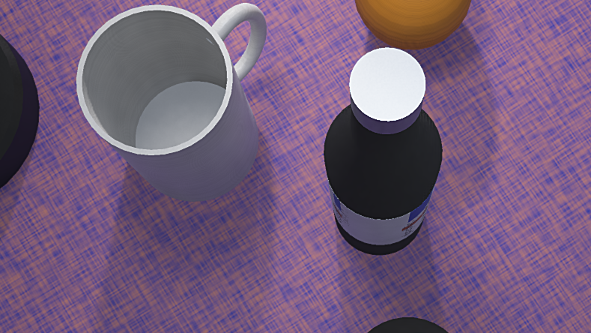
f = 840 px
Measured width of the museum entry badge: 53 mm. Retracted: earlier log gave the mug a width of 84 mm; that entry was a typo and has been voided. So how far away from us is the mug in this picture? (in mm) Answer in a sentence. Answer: The z-distance from the camera to the mug is 564 mm.
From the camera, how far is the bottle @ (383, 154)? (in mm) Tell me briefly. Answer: The camera is separated from the bottle @ (383, 154) by 372 mm.
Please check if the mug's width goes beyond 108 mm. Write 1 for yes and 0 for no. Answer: 0
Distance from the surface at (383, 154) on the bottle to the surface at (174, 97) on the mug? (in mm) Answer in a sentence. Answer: The direct distance between the surface at (174, 97) on the mug and the surface at (383, 154) on the bottle works out to 246 mm.
